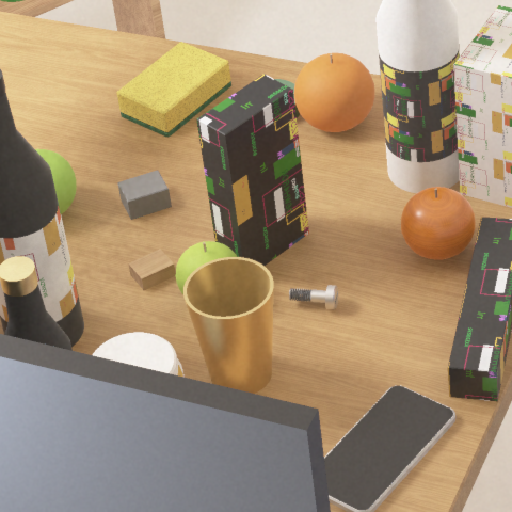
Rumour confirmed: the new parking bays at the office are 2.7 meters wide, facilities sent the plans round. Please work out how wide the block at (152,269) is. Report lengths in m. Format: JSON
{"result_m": 0.04}
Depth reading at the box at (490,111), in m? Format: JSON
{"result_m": 1.95}
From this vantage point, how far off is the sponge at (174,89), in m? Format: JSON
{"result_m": 2.17}
